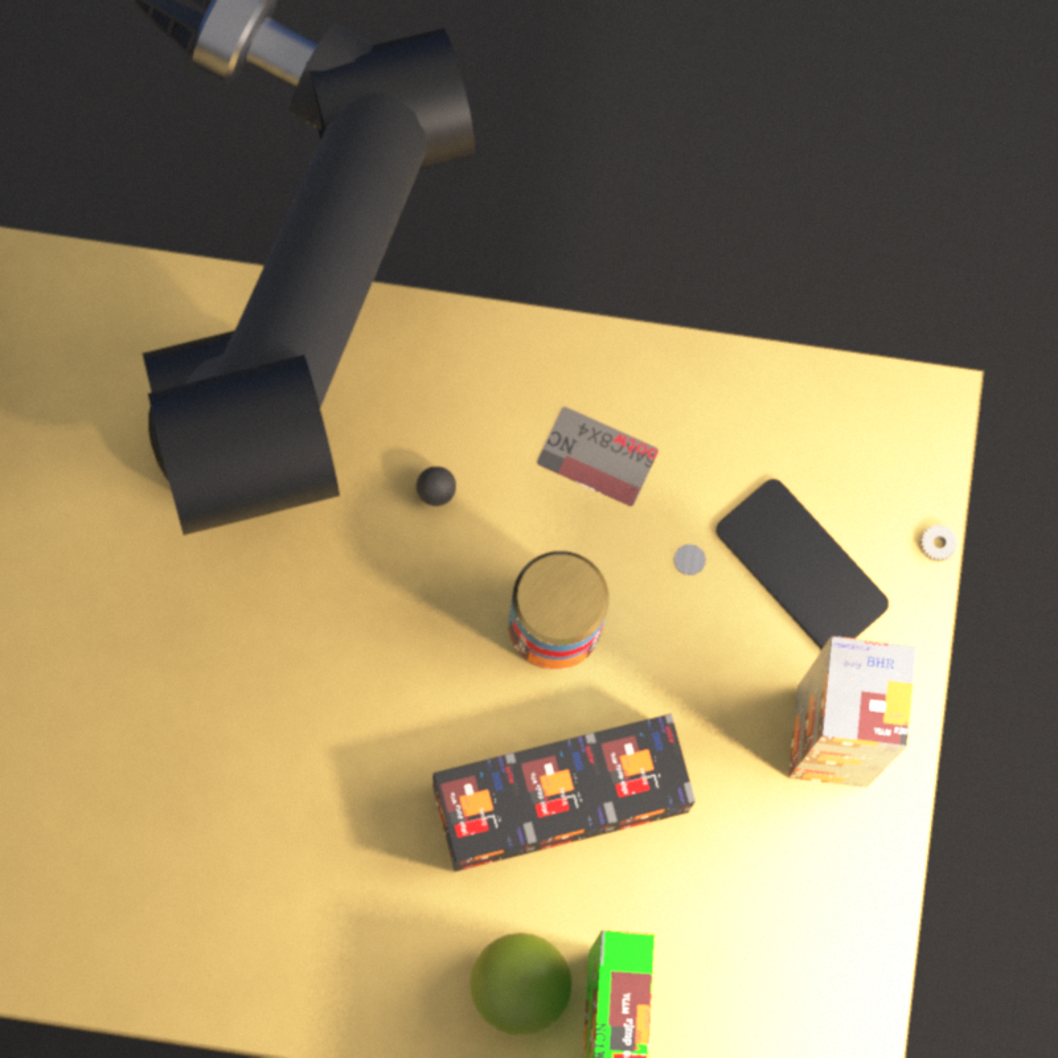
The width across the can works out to 0.07 m.
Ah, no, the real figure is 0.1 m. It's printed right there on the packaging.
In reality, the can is 0.1 m wide.
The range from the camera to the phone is 3.37 m.
